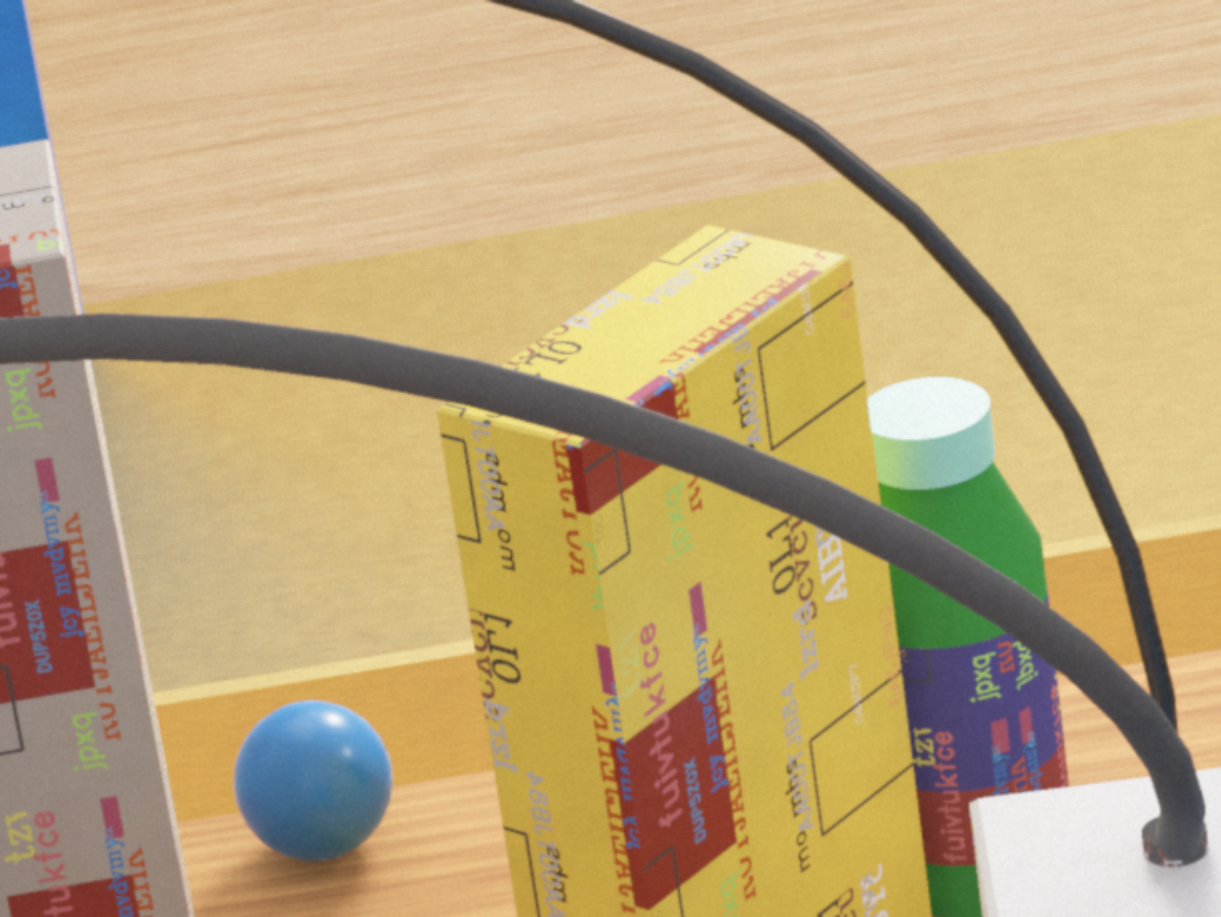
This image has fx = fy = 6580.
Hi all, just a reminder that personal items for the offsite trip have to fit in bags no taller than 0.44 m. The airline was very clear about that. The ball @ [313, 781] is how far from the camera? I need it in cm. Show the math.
Physical size: about 3.8 cm
Edge pixels: (235, 780), (391, 780)
Size in pixels = 391 - 235 = 156 px
Distance = focal length * physical size / size in pixels = 6580 * 3.8 / 156 = 160.3 cm
